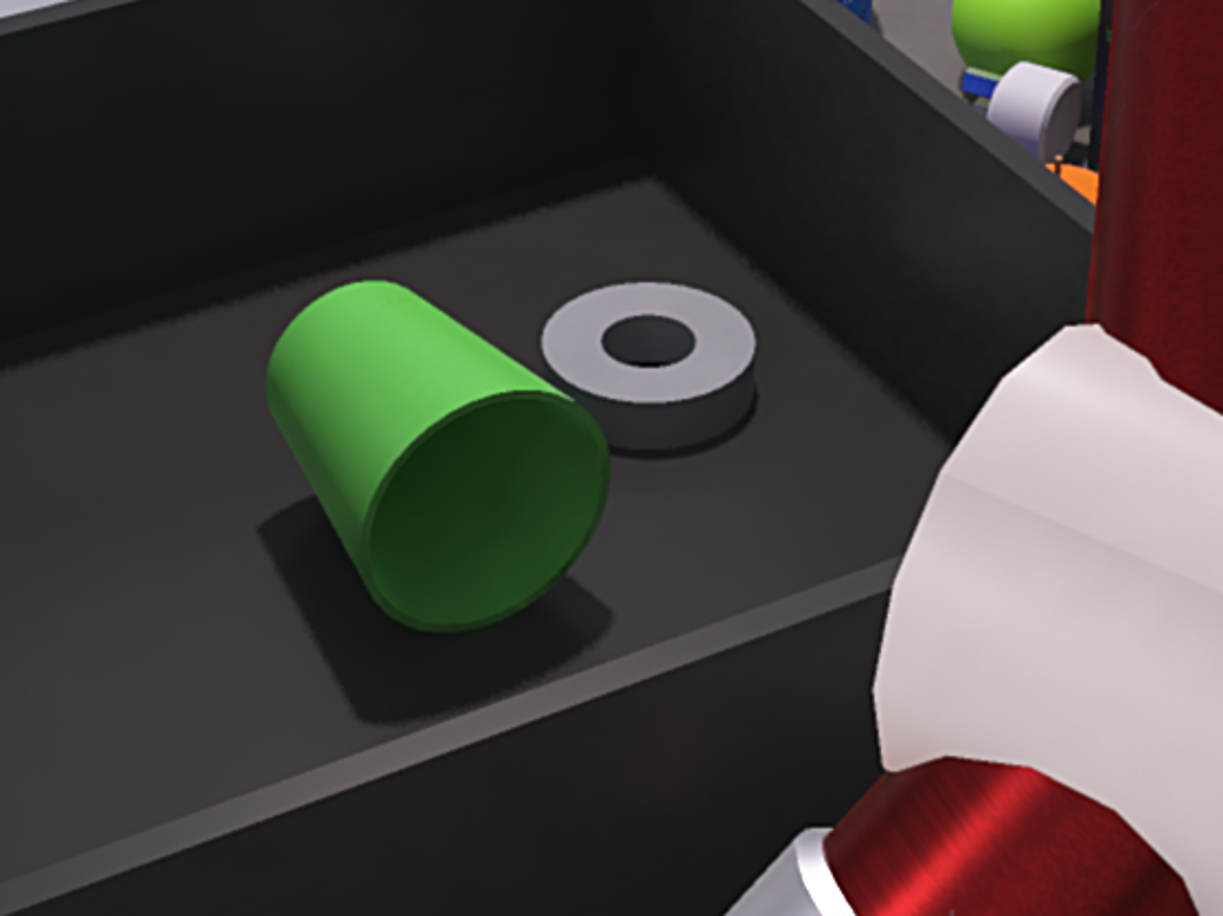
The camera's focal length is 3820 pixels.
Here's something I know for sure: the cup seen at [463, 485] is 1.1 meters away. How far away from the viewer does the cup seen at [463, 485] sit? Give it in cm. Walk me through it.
Depth ≈ 110.0 cm (given)
There's nothing to calculate: the depth is 110.0 cm.
